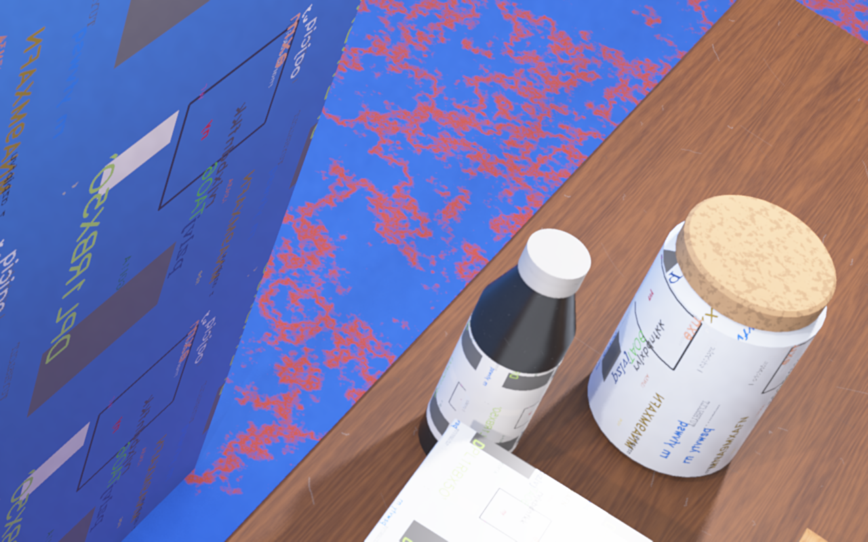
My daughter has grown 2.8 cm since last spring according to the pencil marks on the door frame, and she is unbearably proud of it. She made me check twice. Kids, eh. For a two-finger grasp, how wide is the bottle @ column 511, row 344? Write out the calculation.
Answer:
Depth ≈ 90.8 cm
Edge pixels: (464, 328), (555, 373)
Apparent size = √((555 − 464)² + (373 − 328)²) = 102 px
Focal length ≈ 1960 px
True size = depth × apparent size / focal length = 90.8 × 102 / 1960 = 4.7 cm
